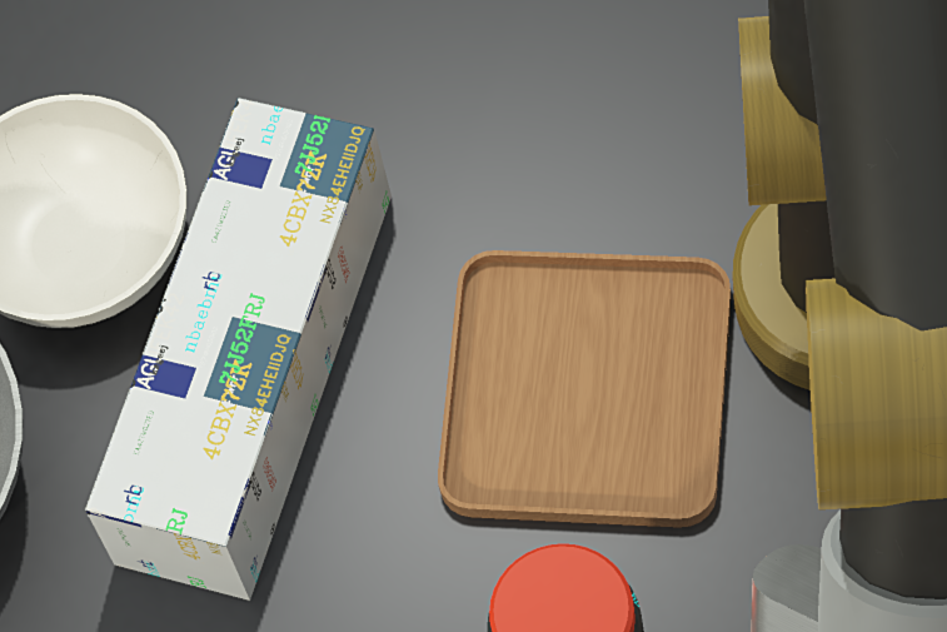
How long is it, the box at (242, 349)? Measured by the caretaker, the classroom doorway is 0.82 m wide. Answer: approx. 0.23 m
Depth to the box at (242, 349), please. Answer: approx. 1.6 m
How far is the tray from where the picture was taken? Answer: approx. 1.64 m
